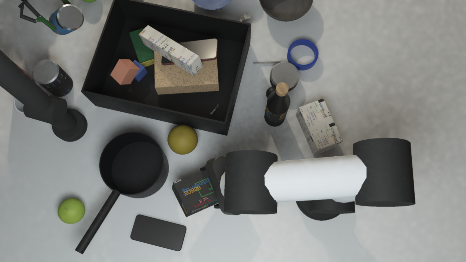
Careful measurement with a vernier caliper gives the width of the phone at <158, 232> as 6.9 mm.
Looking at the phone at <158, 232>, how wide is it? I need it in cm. I think there's been a mix-up: it looks like 6.9 cm, not 6.9 mm.
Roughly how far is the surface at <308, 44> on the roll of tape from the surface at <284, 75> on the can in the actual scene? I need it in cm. 13.5 cm
